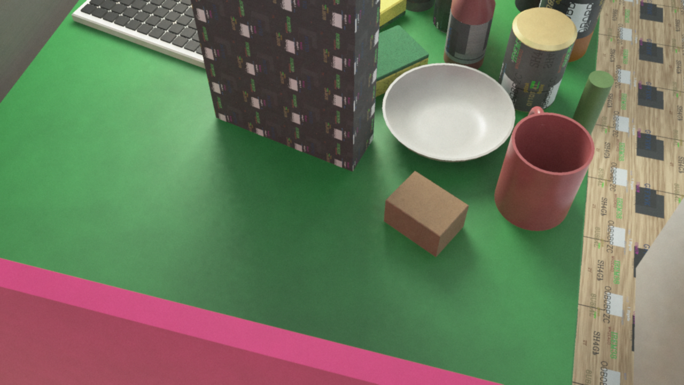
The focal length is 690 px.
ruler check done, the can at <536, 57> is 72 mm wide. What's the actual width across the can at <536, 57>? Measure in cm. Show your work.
Physical span = 7.2 cm (as stated)
There's nothing to calculate: the width is 7.2 cm.
